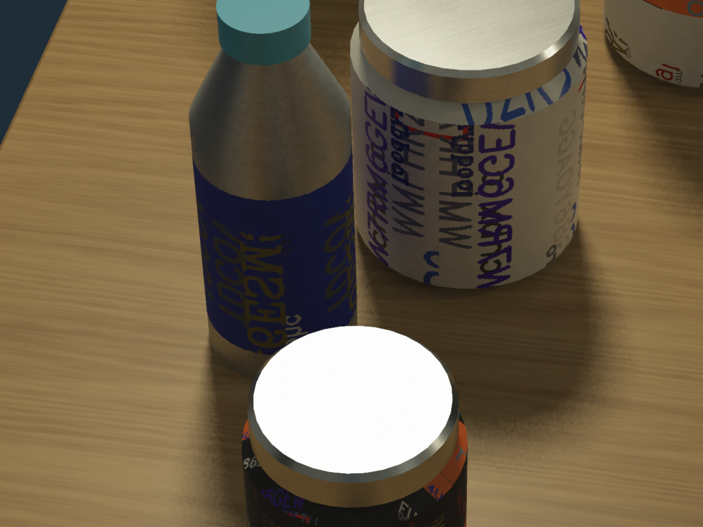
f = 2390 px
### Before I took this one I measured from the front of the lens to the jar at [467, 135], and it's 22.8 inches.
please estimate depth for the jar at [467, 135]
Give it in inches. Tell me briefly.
The camera is 22.8 inches from the jar at [467, 135].

